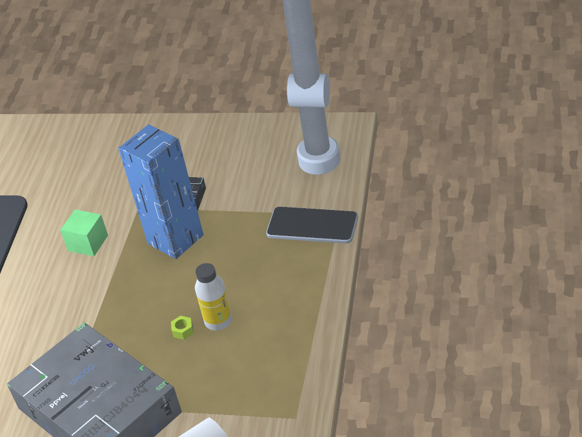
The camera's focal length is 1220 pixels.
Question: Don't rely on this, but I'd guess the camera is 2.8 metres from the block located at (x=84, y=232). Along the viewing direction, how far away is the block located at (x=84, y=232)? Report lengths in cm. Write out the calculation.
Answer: Real span ≈ 7.8 cm
Edges: (61, 228), (107, 237)
Span in pixels = √((107 - 61)² + (237 - 228)²) = 47 px
Depth = focal length × real span / span in pixels = 1220 × 7.8 / 47 = 202.5 cm
